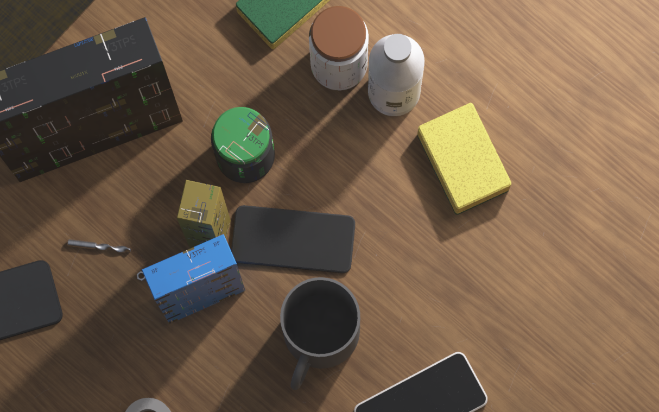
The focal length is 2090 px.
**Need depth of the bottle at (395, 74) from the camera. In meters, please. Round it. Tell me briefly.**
Depth: 2.3 m.

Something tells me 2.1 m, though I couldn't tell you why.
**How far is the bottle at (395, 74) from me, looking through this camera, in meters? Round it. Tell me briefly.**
It's 2.3 m away.

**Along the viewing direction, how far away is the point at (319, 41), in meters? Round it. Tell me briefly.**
Estimated at 2.3 m.

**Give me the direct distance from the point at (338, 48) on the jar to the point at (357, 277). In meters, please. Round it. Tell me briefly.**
It comes to 0.3 m.

